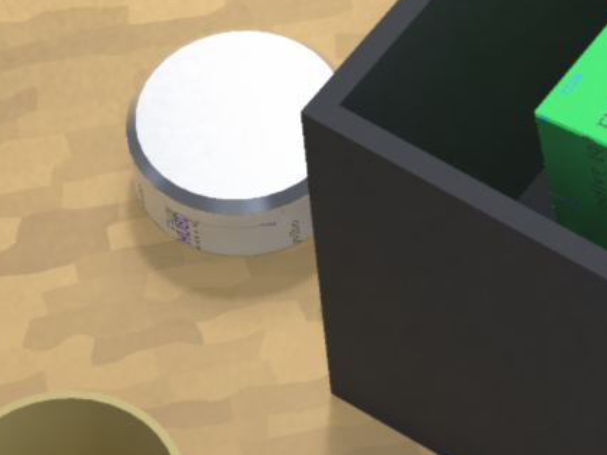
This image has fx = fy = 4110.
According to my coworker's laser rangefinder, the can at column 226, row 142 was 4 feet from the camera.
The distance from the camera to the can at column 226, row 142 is 4 feet.
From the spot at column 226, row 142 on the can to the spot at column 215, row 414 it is 0.3 feet.
